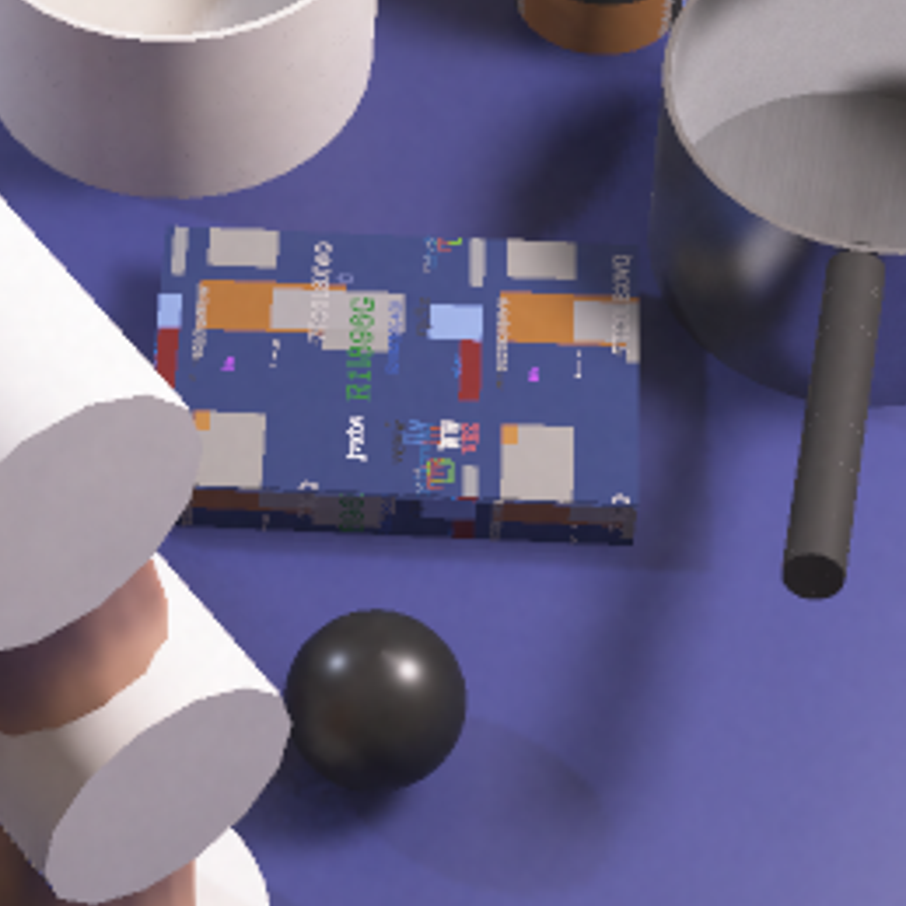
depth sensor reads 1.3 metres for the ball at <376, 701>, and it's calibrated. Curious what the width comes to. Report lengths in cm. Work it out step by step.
Depth = 130.0 cm, as given
Endpoints: (310, 765), (436, 639)
Size in pixels = √((436 - 310)² + (765 - 639)²) = 178 px
Focal length ≈ 3720 px
Physical size = depth · size in pixels / focal length = 130.0 · 178 / 3720 = 6.2 cm
